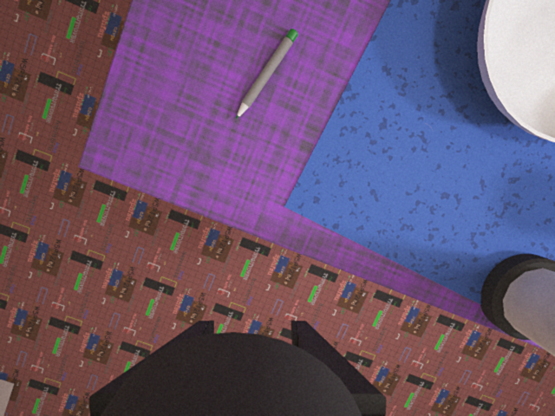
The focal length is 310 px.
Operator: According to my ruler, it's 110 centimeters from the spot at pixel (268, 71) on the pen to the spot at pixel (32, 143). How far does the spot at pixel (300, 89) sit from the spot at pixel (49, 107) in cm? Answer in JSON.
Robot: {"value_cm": 107.1}
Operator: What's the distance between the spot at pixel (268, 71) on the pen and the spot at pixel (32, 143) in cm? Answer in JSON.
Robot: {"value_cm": 110}
